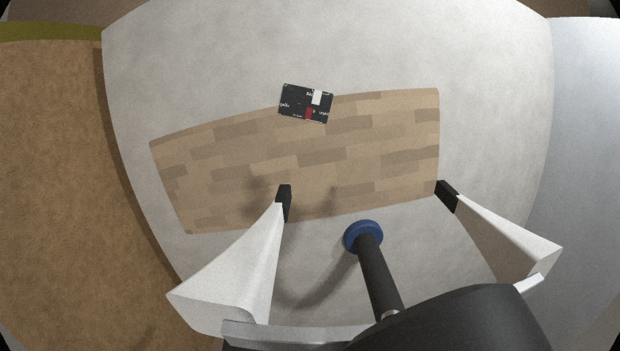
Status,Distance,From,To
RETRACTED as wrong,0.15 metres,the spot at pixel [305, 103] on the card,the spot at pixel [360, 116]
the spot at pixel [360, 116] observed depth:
0.363 metres
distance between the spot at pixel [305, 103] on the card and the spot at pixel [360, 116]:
0.098 metres
